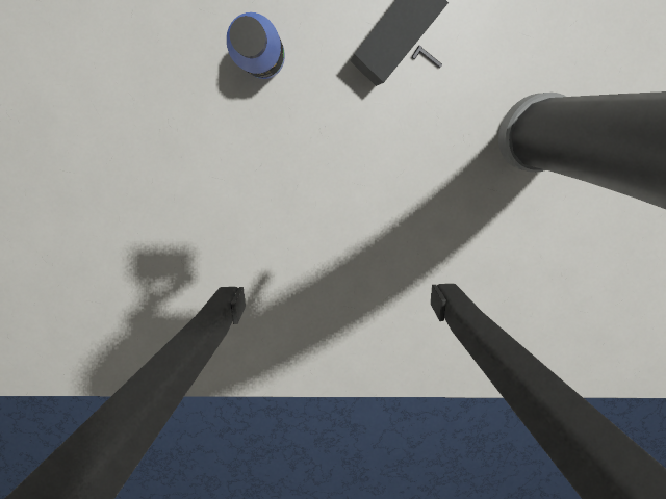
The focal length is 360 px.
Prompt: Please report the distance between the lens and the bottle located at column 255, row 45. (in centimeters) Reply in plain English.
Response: Roughly 30.7 centimeters from the viewpoint.

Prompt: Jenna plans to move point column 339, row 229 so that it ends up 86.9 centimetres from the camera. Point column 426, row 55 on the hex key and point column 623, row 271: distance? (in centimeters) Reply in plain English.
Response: roughly 41.5 centimeters

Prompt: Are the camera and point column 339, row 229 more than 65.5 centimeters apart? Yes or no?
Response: no

